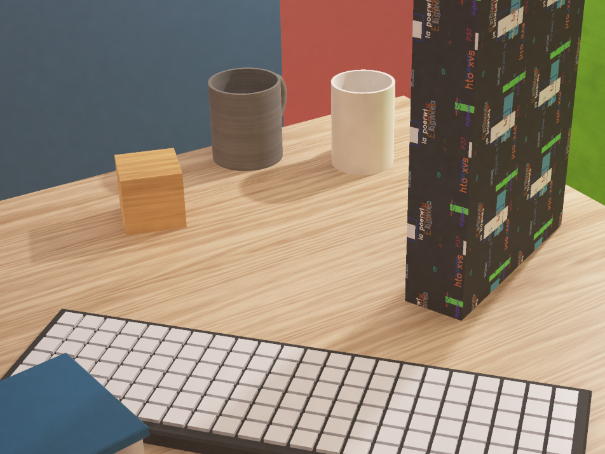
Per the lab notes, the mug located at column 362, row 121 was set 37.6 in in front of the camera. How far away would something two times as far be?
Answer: 75.2 in
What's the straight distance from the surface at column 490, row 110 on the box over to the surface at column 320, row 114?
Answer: 83 in
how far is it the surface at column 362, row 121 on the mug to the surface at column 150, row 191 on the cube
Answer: 7.8 in
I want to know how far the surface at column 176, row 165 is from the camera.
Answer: 35.2 in
